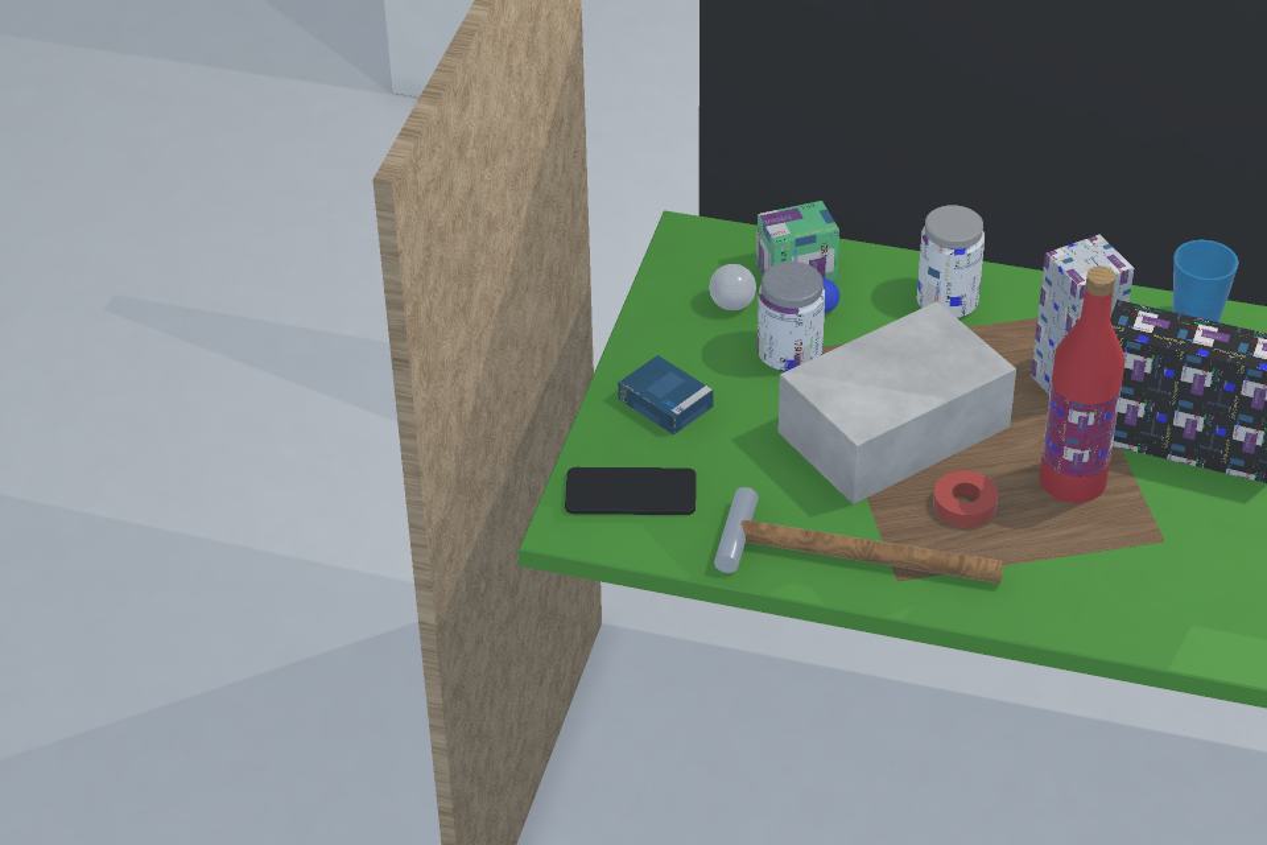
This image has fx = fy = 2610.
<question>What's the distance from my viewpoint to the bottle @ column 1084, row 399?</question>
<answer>It's 2.84 m away.</answer>
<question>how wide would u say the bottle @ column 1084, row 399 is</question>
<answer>Somewhere near 0.07 m.</answer>
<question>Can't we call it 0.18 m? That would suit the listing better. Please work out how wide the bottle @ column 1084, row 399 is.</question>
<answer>Roughly 0.07 m.</answer>
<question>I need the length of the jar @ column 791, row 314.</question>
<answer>Looks like 0.13 m.</answer>
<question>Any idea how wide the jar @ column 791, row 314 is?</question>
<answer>Around 0.08 m, I'd say.</answer>
